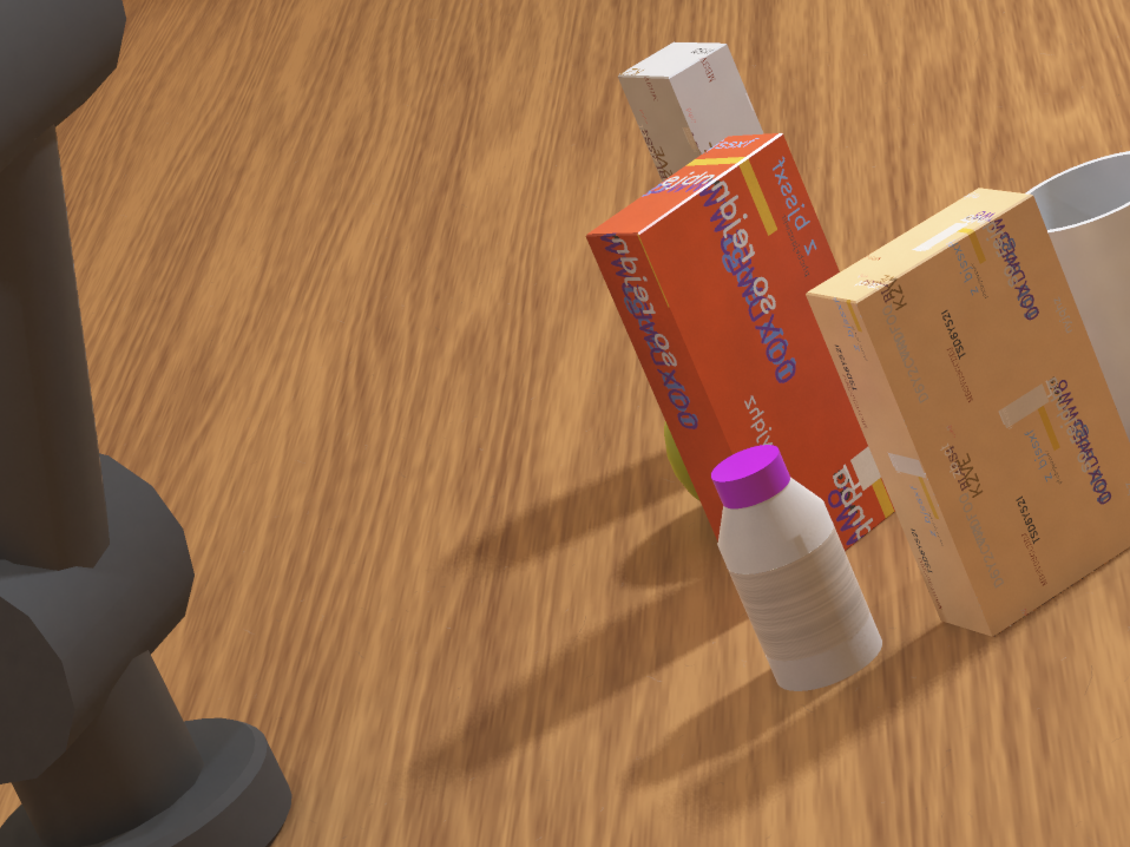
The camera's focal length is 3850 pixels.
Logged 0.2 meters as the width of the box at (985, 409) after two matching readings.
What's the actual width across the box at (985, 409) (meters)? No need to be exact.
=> 0.2
